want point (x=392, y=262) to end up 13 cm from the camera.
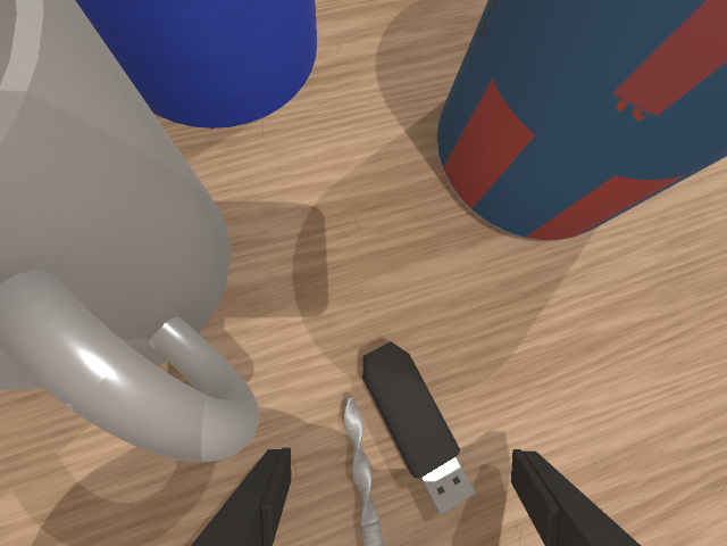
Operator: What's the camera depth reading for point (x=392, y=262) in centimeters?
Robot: 13.5 cm.
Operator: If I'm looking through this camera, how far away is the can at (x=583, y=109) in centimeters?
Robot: 8.1 cm.
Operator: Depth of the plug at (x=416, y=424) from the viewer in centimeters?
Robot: 11.3 cm.
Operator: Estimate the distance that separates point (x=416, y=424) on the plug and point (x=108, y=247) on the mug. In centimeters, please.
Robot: 8.9 cm.
